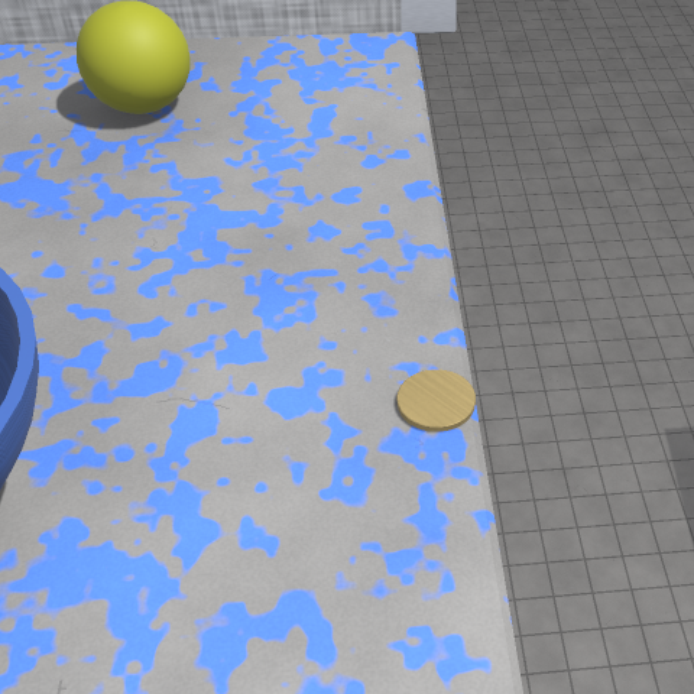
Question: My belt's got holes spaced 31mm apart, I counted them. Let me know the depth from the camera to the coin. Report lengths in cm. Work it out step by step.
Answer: True size ≈ 1.8 cm
Opposite edges: (398, 400), (474, 400)
Size in pixels = 474 − 398 = 76 px
Focal length ≈ 990 px
Distance = focal length × true size / size in pixels = 990 × 1.8 / 76 = 23.4 cm
